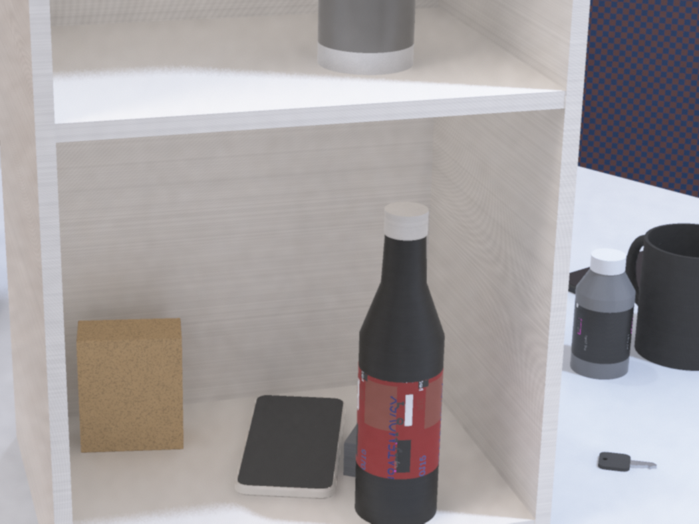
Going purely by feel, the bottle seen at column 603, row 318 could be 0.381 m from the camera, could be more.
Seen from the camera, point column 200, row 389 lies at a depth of 1.364 m.
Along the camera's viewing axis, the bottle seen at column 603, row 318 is 1.433 m out.
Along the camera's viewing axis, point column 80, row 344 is 1.249 m out.
